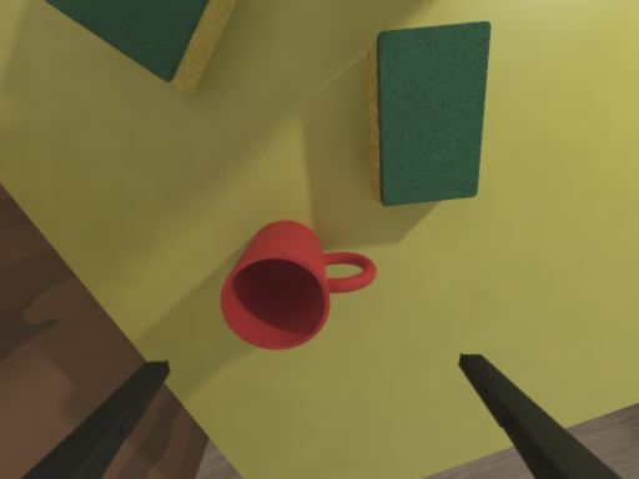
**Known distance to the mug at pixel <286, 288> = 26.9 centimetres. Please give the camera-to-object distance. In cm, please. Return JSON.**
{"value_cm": 26.9}

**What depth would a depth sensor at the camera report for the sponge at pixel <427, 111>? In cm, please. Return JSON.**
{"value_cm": 19.4}

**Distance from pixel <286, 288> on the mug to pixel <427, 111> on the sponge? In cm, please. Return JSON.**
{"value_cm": 19.5}

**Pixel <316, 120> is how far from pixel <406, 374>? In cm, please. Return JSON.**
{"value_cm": 29.3}

